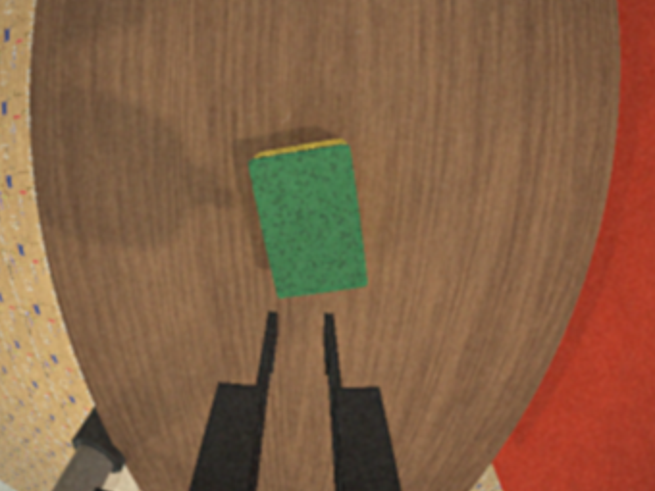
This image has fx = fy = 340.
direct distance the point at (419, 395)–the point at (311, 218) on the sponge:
23.5cm
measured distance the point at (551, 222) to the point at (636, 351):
36.1cm
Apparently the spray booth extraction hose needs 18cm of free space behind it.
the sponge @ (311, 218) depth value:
21.1cm
